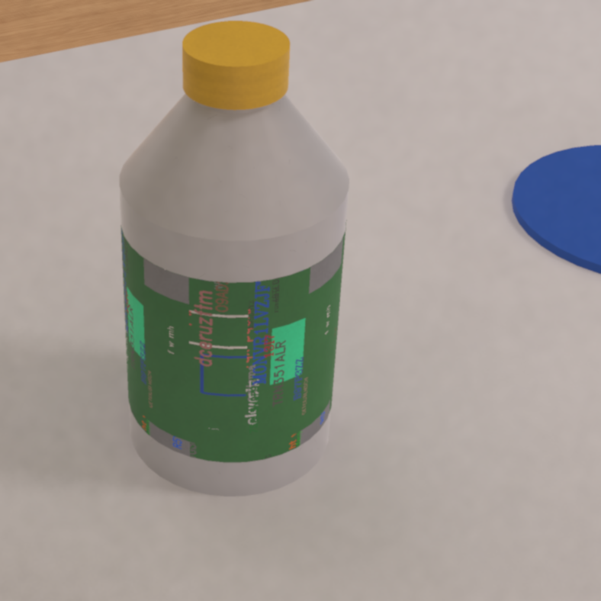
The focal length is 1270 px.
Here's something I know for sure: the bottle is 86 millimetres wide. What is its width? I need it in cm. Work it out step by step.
Real size = 8.6 cm (from the question)
There's nothing to calculate: the width is 8.6 cm.
